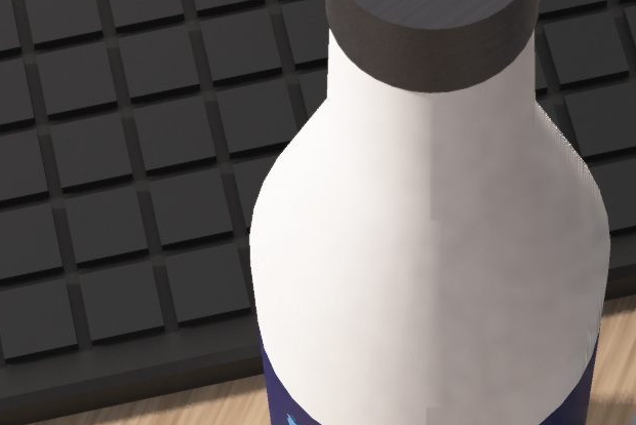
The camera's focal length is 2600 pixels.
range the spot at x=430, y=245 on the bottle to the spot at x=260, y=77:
0.202 m
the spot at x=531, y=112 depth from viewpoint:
0.385 m
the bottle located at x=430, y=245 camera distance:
0.394 m
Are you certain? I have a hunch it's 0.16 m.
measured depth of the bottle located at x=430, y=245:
0.394 m
